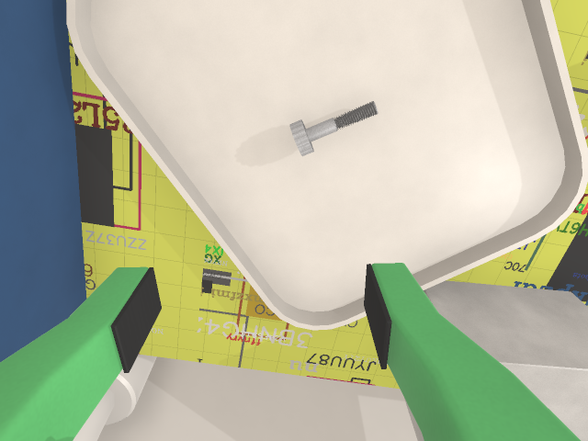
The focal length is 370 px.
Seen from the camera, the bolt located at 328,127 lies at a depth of 254 mm.
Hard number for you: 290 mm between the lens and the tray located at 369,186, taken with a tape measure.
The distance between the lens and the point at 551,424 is 53 mm.
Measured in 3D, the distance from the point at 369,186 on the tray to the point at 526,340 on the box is 159 mm.
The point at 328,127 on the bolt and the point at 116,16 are 155 mm apart.
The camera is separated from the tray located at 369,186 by 290 mm.
